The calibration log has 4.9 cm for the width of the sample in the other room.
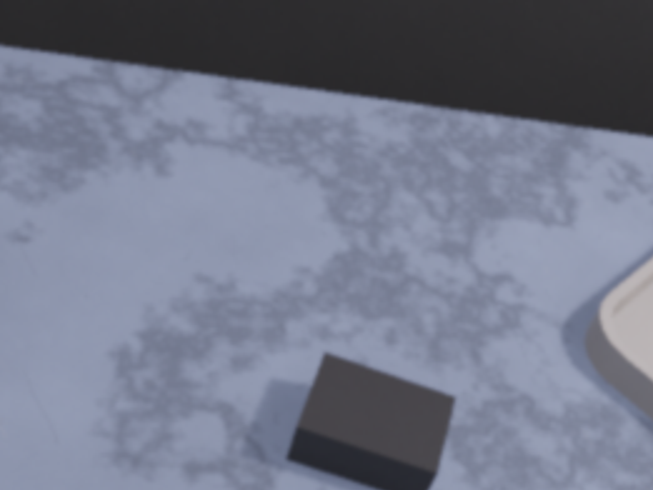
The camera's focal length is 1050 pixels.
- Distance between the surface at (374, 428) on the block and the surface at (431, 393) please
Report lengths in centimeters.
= 2.8
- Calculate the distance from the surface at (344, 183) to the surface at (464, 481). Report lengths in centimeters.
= 15.4
